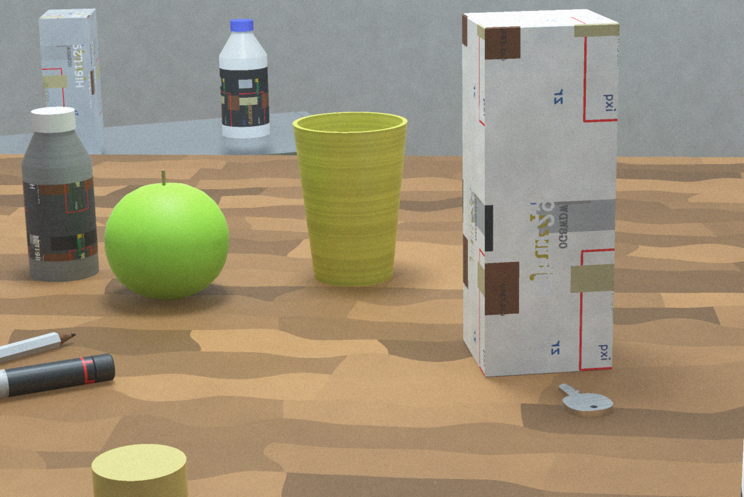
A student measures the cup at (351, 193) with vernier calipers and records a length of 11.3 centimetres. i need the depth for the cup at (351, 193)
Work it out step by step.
Physical size ~ 11.3 cm (as stated)
Endpoints: (350, 112), (350, 286)
Size in the image = 286 - 112 = 174 px
Focal length ~ 1560 px
Depth = focal length * physical size / size in the image = 1560 * 11.3 / 174 = 101.3 cm
